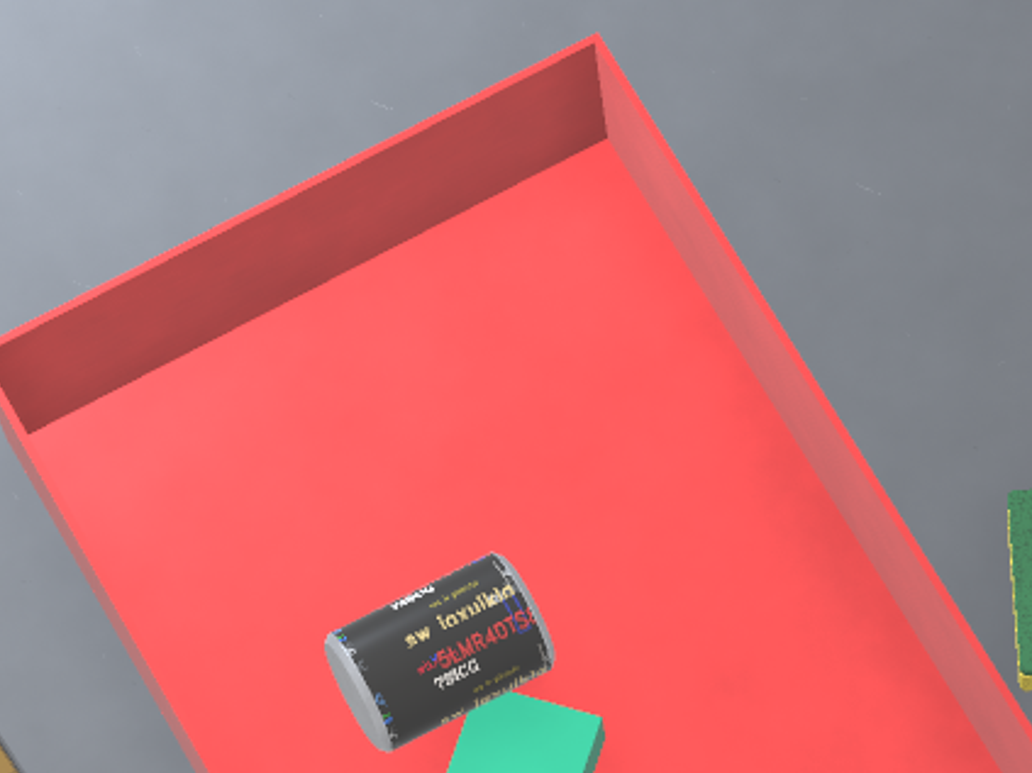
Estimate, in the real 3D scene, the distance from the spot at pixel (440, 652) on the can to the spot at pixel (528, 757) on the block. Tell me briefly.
About 9 cm apart.
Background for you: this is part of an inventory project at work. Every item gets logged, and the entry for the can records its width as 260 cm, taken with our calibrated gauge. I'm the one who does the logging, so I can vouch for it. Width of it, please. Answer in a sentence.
About 7 cm, going by the photo. Is 260 cm a typo?
